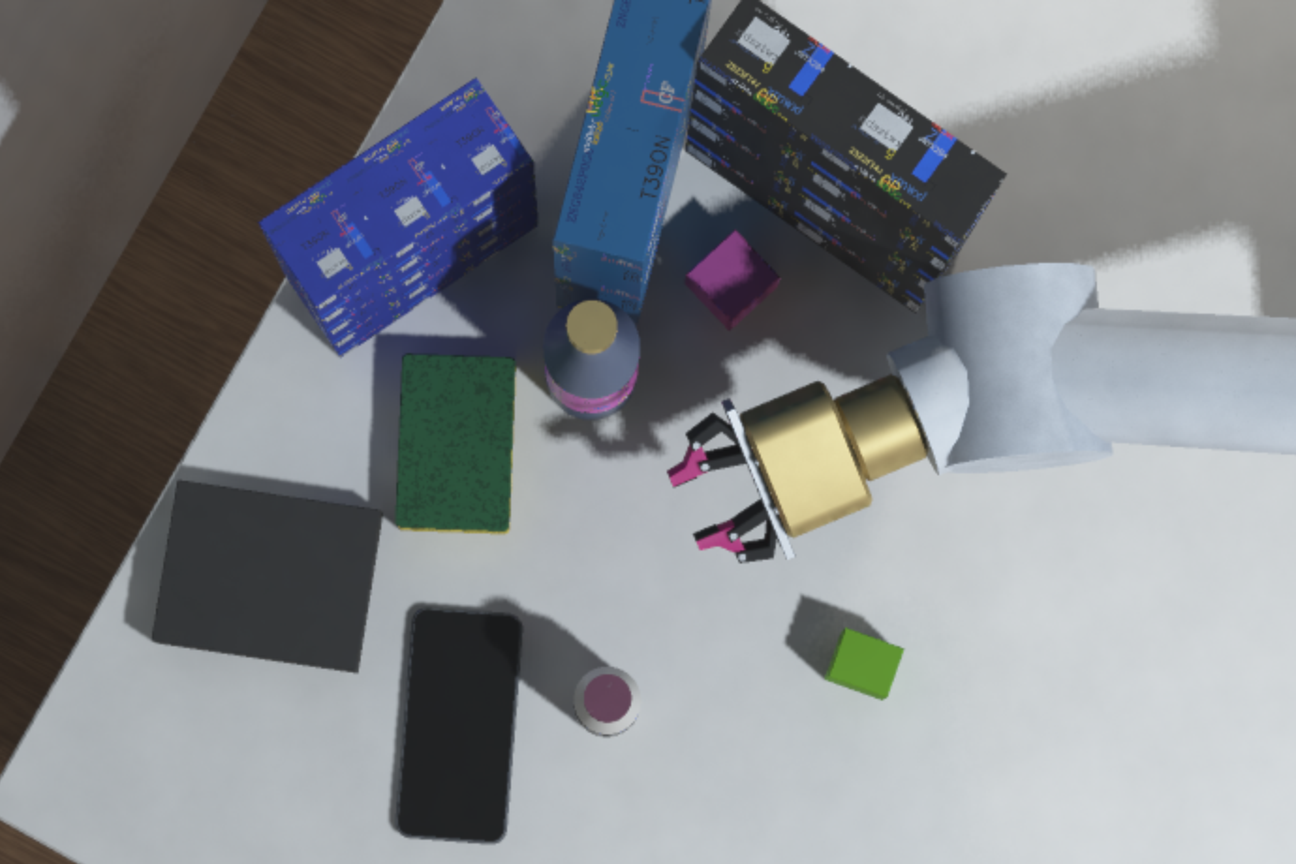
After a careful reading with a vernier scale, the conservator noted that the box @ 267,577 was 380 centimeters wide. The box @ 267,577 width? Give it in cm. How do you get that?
380 centimeters can't be right, so I'll go by the picture.
Depth ≈ 243.1 cm
Endpoints: (163, 560), (371, 592)
Size in the image = √((371 - 163)² + (592 - 560)²) = 210 px
Focal length ≈ 3770 px
Physical size = depth × size in the image / focal length = 243.1 × 210 / 3770 = 13.5 cm
